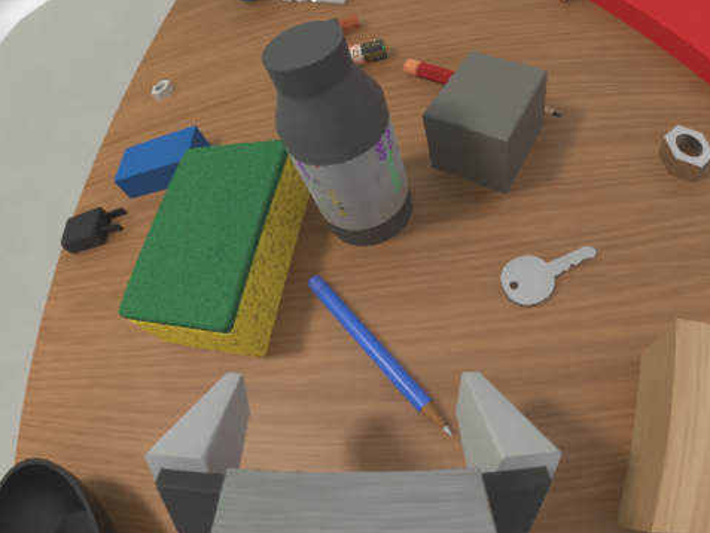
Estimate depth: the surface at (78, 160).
Around 1717mm.
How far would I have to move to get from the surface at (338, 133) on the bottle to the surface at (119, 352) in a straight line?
Estimated: 175mm.
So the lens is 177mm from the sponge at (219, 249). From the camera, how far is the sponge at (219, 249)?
From what you told me, 177mm.
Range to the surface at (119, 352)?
That's 212mm.
